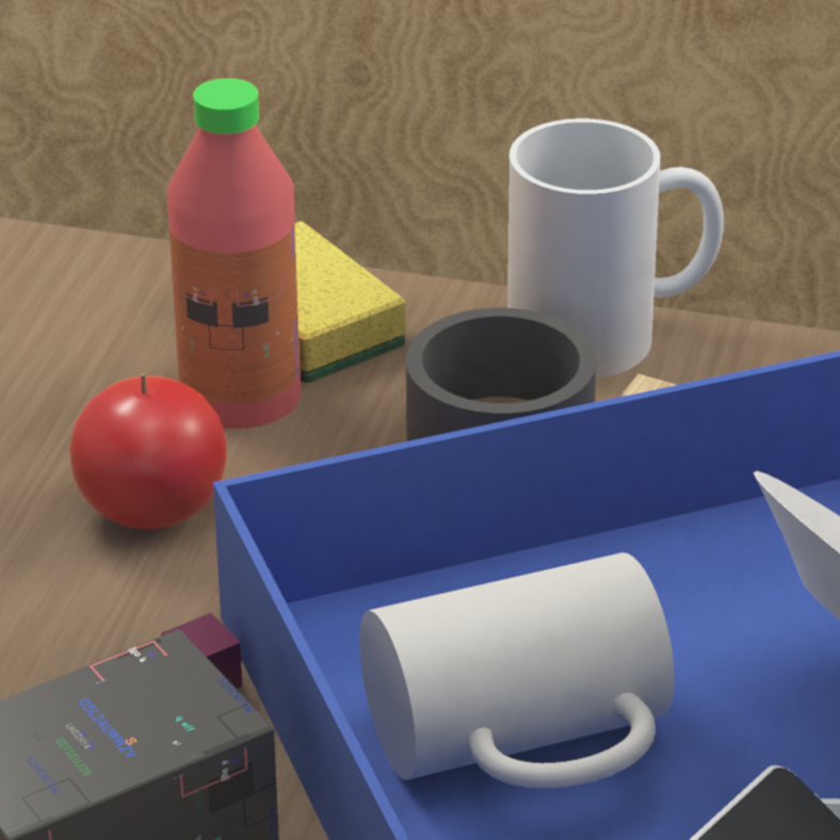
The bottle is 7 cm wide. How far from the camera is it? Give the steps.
Physical size = 7.0 cm (as stated)
Edges: (170, 256), (295, 251)
Size in the image = sqrt((295 - 170)^2 + (256 - 251)^2) = 125 px
Focal length ≈ 2950 px
Depth = focal length * physical size / size in the image = 2950 * 7.0 / 125 = 165.2 cm
